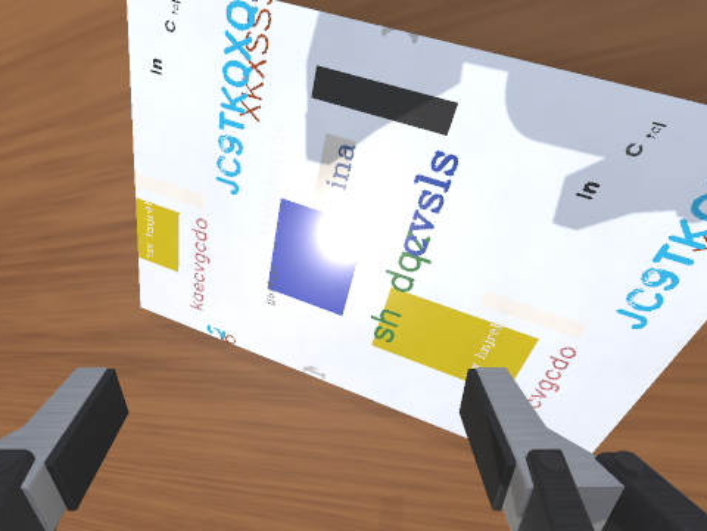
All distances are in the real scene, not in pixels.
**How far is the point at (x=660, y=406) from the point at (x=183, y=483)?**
about 32.6 cm

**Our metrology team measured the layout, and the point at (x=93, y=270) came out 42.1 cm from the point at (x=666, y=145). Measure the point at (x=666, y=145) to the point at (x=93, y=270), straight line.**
42.1 cm

